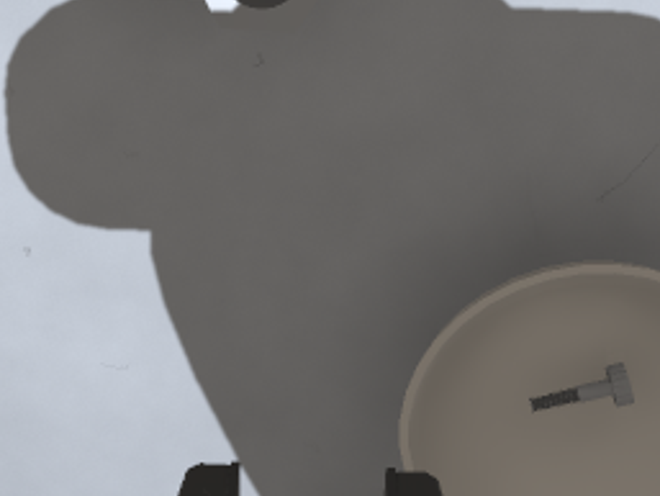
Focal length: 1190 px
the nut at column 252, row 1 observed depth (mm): 352
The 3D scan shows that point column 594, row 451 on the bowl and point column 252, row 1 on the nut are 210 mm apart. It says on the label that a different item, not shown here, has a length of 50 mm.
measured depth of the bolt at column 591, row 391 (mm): 420
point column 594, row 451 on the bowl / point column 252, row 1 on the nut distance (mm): 210
